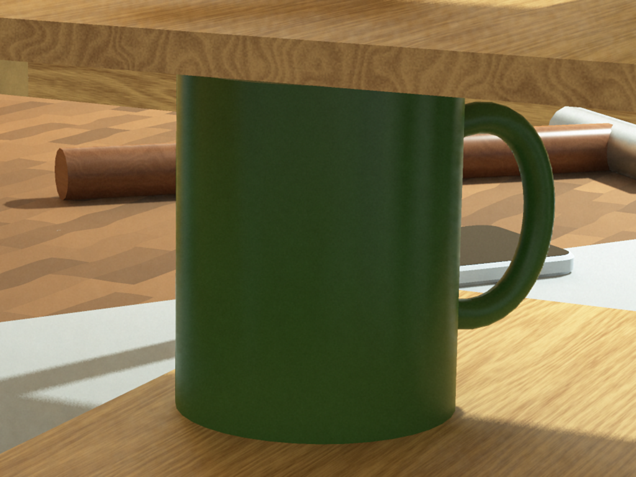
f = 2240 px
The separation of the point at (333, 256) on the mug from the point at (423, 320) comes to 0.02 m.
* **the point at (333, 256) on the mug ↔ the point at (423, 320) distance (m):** 0.02
